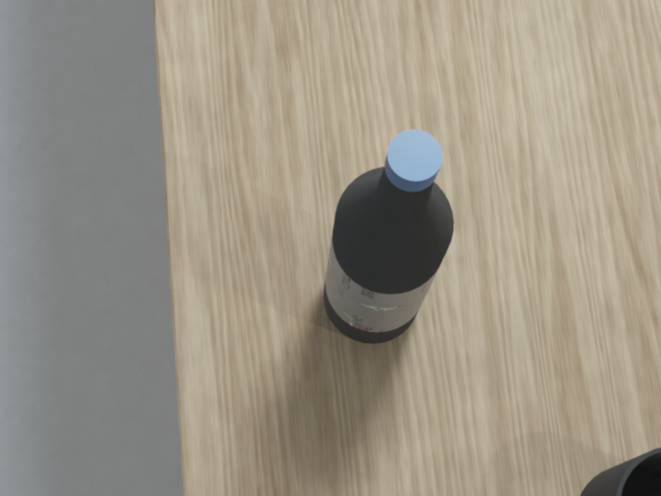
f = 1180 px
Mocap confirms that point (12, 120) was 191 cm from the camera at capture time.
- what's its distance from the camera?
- 191 cm
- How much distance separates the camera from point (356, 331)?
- 88.9 cm
